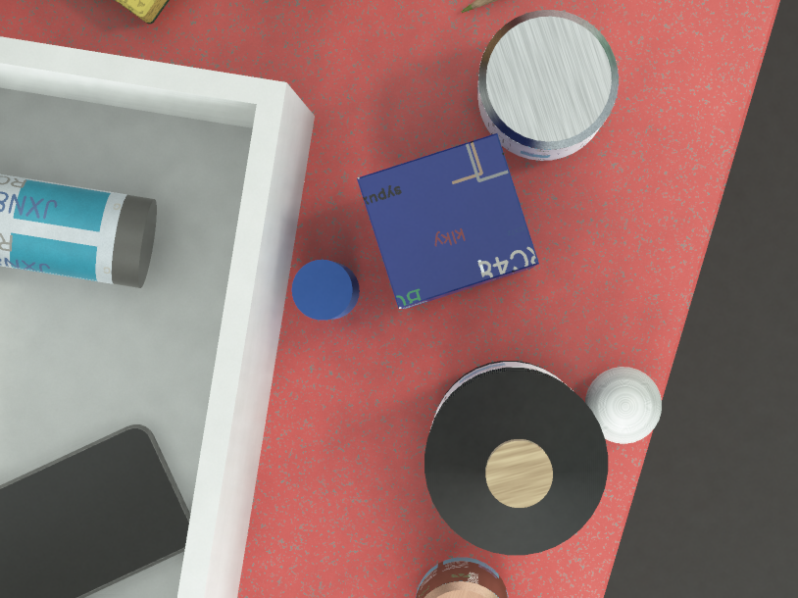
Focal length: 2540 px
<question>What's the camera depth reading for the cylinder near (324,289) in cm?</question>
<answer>135.9</answer>
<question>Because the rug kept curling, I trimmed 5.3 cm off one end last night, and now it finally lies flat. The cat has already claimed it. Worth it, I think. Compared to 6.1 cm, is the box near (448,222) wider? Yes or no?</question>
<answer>yes</answer>
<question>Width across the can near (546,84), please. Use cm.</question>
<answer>7.3</answer>
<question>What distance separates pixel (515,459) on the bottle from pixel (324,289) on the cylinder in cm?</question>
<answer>25.6</answer>
